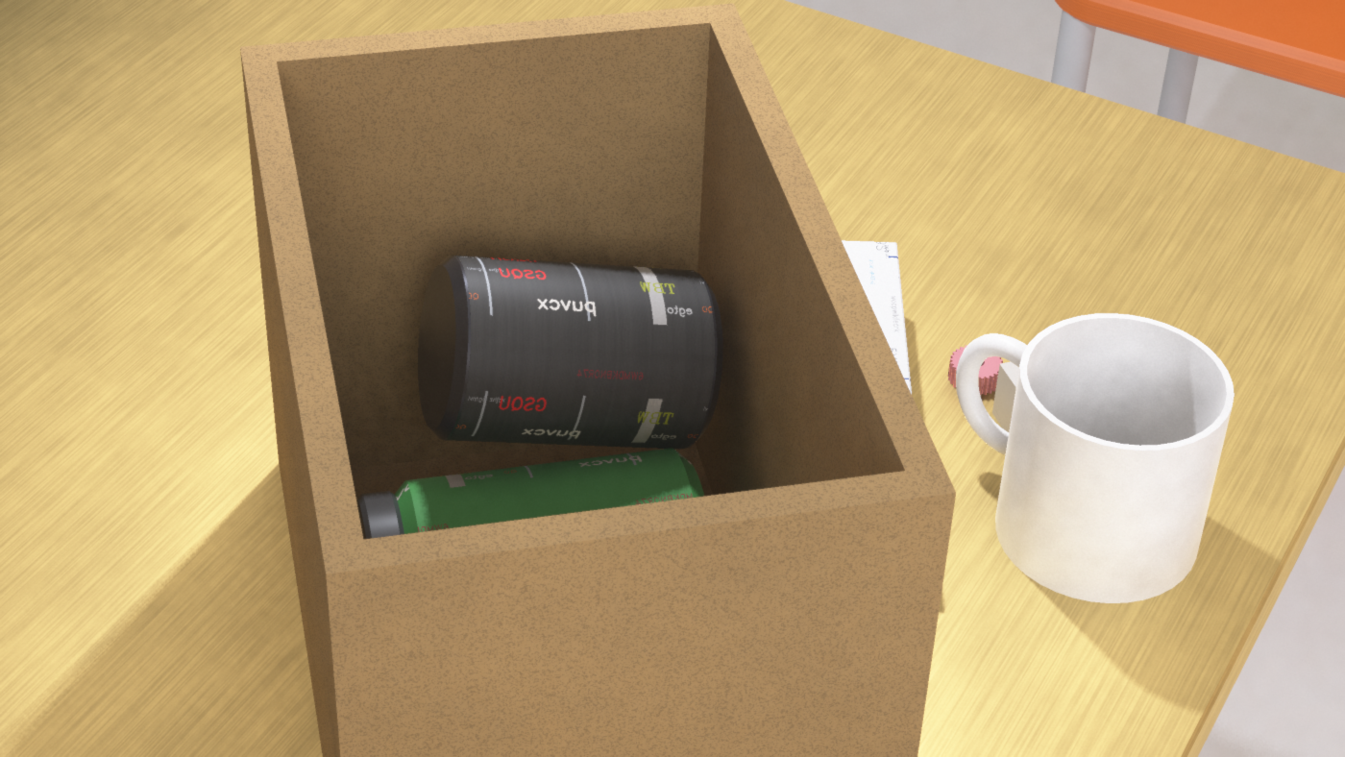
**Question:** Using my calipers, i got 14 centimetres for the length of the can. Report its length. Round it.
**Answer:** 14 centimetres

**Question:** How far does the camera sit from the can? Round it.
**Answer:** 109 centimetres

